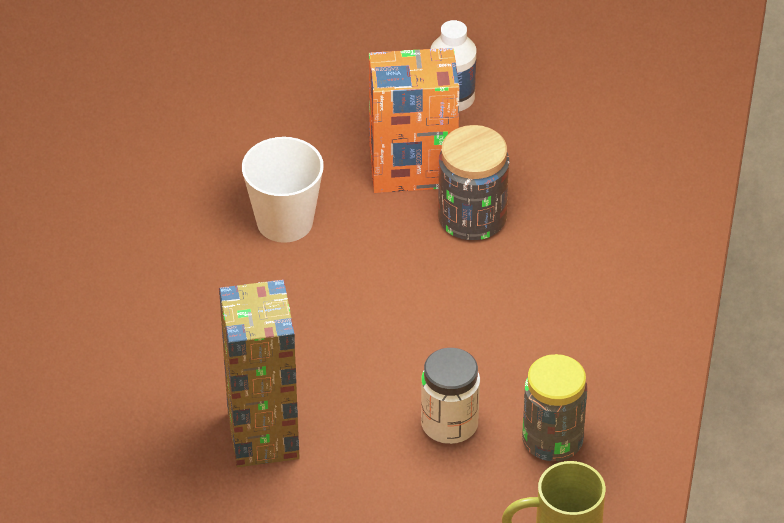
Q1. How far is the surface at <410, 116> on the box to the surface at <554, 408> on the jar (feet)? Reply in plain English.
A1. 1.4 ft or so.

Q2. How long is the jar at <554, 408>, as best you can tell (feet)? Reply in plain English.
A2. Roughly 0.4 ft at its longest.

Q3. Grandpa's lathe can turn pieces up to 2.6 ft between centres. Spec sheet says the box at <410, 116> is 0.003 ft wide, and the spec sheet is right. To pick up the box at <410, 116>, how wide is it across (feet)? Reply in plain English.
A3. It looks closer to 0.3 ft, so I'd double-check that 0.003 ft.

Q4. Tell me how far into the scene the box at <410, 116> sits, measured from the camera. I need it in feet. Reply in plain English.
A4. Roughly 10.4 ft from the viewpoint.

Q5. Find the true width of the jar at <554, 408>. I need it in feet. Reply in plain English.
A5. Somewhere near 0.2 ft.

